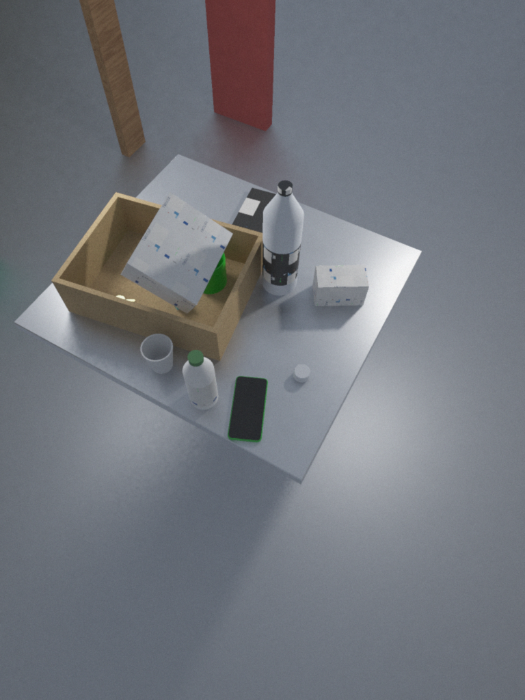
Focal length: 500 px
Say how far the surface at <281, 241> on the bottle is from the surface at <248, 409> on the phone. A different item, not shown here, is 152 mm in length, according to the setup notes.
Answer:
371 mm
